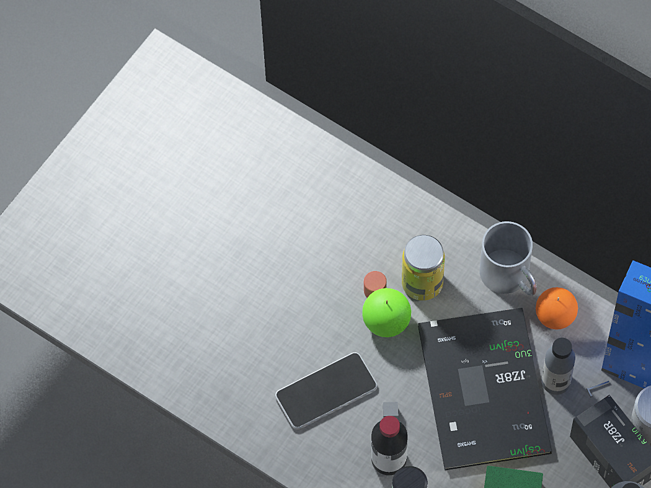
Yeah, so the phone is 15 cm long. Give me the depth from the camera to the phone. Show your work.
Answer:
Real span ≈ 15.0 cm (given)
Edge pixels: (284, 412), (368, 369)
Span in pixels = √((368 - 284)² + (412 - 369)²) = 94 px
Focal length ≈ 2500 px
Distance from the camera = focal length · real span / span in pixels = 2500 · 15.0 / 94 = 398.9 cm
